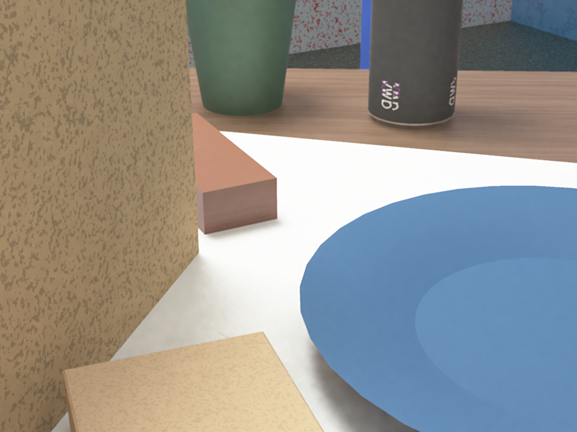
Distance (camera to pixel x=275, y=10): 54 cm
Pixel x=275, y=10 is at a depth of 54 cm.
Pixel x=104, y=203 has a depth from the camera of 30.8 cm.
